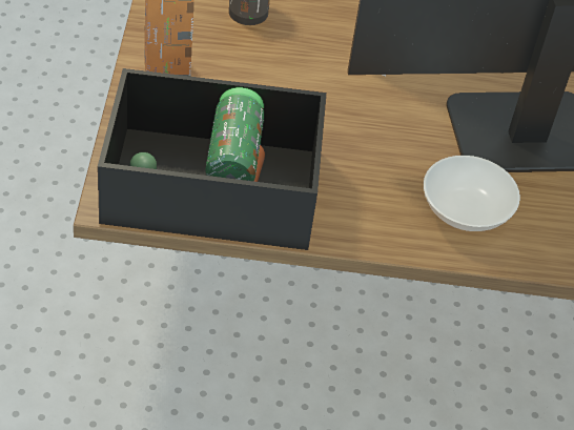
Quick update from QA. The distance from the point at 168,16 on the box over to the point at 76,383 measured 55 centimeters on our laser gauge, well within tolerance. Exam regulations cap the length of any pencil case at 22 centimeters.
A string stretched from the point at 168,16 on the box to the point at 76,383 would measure 55 centimeters.
